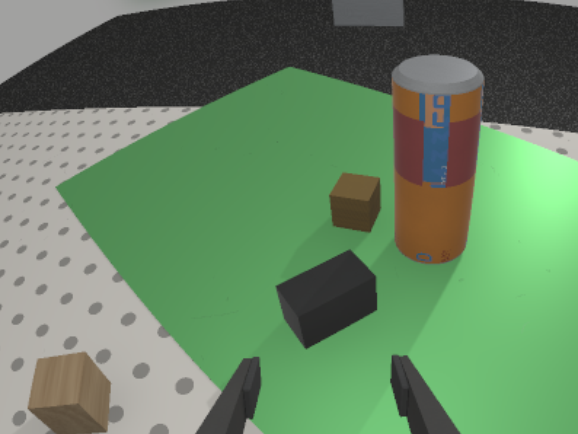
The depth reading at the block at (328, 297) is 10.1 in.
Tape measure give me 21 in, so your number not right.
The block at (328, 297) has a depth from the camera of 21 in.
